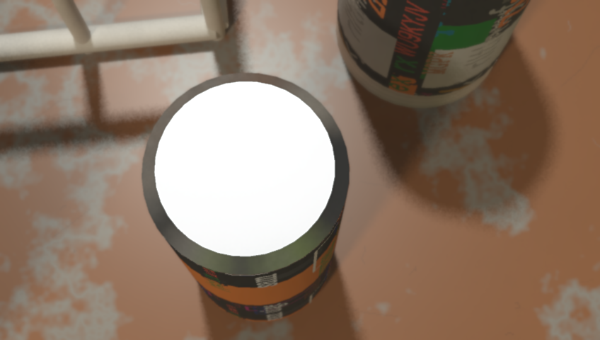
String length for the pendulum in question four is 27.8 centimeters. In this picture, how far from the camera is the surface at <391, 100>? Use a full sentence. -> The range from the camera to the surface at <391, 100> is 39 centimeters.
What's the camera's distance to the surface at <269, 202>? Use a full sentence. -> In camera coordinates, the surface at <269, 202> has a depth of 24.5 centimeters.
